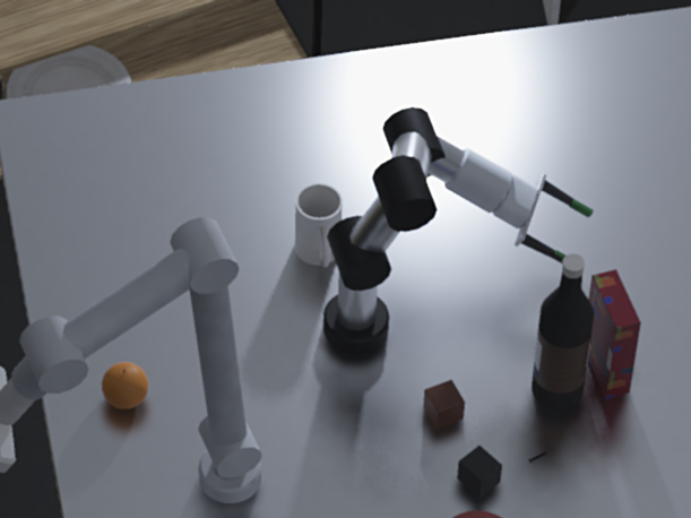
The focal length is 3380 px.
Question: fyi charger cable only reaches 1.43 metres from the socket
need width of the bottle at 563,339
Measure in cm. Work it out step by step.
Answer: Depth ≈ 475.5 cm
Edges: (539, 328), (590, 334)
Apparent size = sqrt((590 - 539)^2 + (334 - 328)^2) = 51 px
Real size = depth * apparent size / focal length = 475.5 * 51 / 3380 = 7.2 cm
